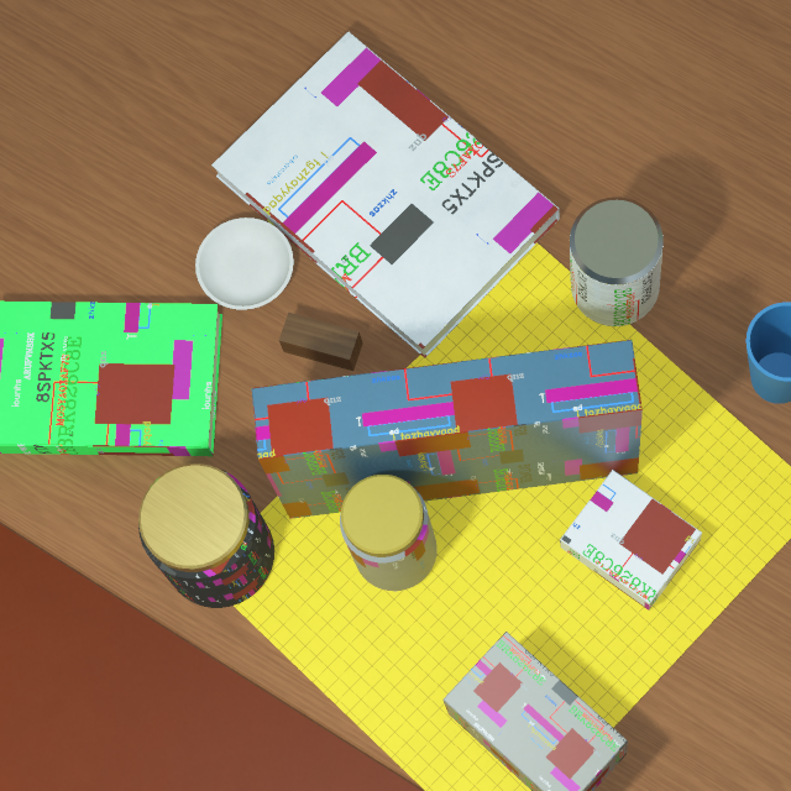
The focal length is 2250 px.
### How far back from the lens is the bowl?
Around 6.2 ft.

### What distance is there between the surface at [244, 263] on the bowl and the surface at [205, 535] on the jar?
Around 1 ft.

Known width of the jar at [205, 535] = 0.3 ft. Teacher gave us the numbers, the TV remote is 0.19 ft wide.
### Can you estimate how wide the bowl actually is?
Around 0.3 ft.

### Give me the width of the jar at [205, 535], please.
0.3 ft.

